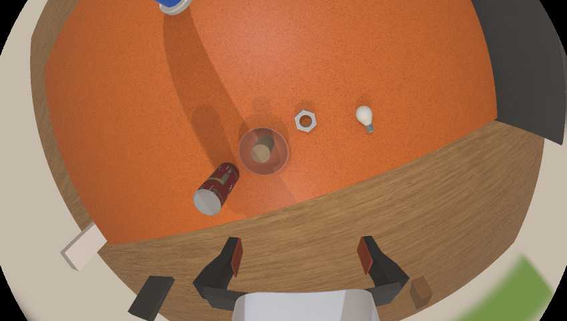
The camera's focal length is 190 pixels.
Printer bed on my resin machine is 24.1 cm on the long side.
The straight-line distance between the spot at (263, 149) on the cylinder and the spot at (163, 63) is 31.9 cm.
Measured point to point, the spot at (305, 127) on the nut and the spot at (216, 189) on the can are 20.1 cm apart.
